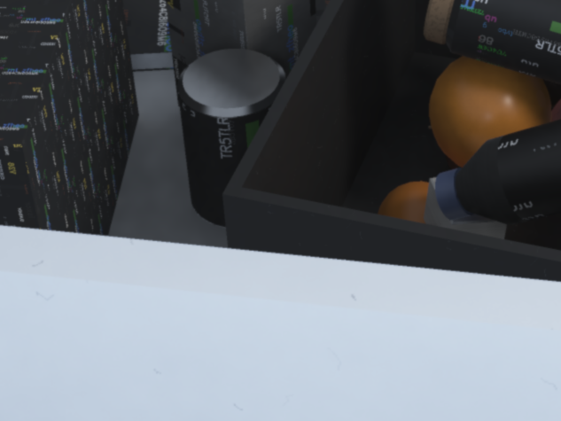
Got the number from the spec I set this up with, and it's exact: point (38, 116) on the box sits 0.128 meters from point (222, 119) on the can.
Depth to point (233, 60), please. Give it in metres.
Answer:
Roughly 0.851 meters.
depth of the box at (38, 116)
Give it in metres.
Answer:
Roughly 0.724 meters.
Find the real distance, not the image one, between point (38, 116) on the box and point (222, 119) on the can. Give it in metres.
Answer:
0.128 meters.
